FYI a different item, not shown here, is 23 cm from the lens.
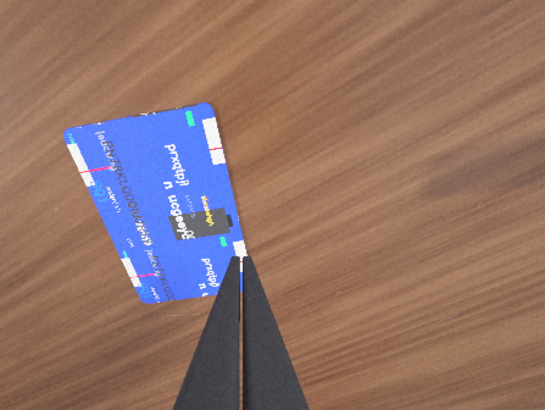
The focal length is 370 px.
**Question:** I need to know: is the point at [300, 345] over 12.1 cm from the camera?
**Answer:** Yes

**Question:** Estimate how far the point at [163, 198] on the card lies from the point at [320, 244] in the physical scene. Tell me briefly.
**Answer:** Around 6.7 cm.

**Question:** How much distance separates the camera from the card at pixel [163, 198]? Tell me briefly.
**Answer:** 14.2 cm, roughly.

